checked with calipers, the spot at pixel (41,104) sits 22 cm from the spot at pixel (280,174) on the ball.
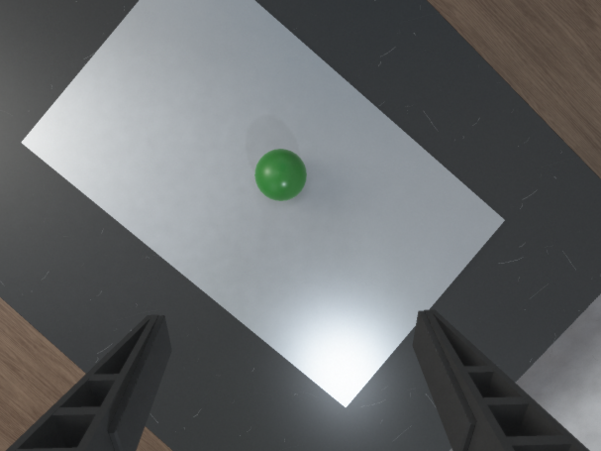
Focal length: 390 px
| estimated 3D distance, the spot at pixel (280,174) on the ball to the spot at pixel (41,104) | 22 cm |
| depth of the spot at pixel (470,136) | 35.3 cm |
